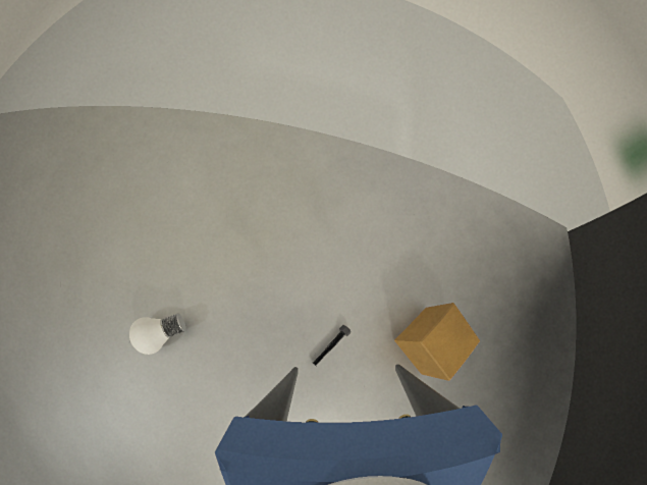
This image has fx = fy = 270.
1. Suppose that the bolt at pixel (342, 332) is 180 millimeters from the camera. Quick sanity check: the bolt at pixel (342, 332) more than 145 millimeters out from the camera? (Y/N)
Y
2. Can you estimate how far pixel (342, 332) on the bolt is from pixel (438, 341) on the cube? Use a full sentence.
The distance from pixel (438, 341) on the cube to pixel (342, 332) on the bolt is 67 millimeters.
